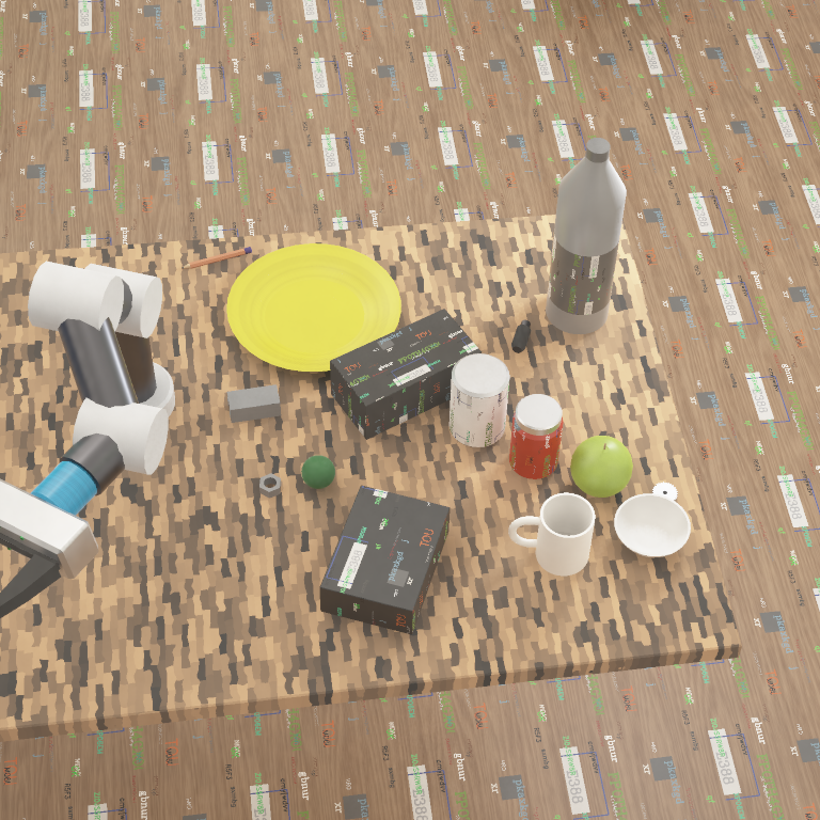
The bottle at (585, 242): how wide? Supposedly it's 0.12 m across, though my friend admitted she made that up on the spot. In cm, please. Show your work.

Depth ≈ 230.3 cm
Edges: (554, 231), (618, 240)
Span in pixels = √((618 − 554)² + (240 − 231)²) = 65 px
Focal length ≈ 1750 px
Real span = depth × span in pixels ÷ focal length = 230.3 × 65 ÷ 1750 = 8.6 cm
